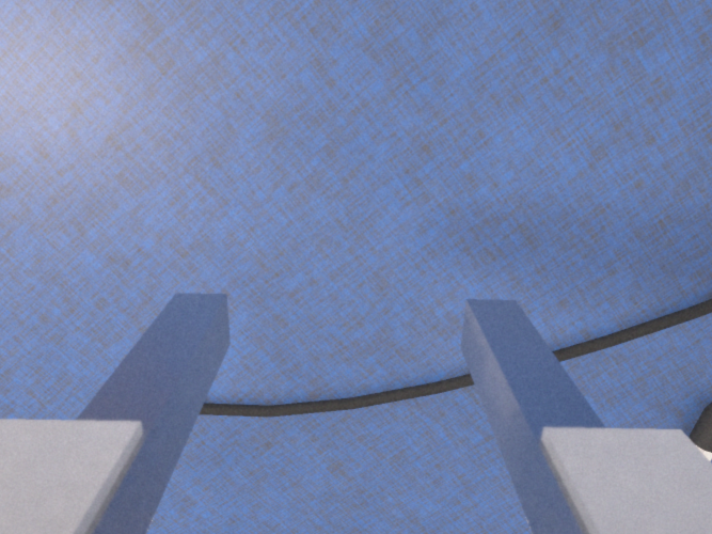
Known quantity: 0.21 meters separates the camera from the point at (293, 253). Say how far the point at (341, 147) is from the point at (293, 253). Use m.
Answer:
~0.05 meters
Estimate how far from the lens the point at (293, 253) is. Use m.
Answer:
0.21 meters
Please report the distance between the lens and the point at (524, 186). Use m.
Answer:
~0.2 meters
